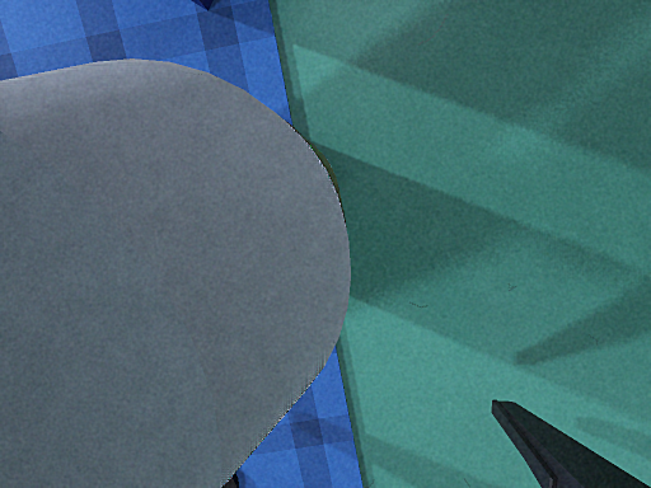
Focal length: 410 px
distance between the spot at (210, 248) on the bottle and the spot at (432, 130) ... 12 cm
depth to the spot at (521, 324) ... 14 cm
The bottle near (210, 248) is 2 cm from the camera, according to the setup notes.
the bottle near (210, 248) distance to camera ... 2 cm
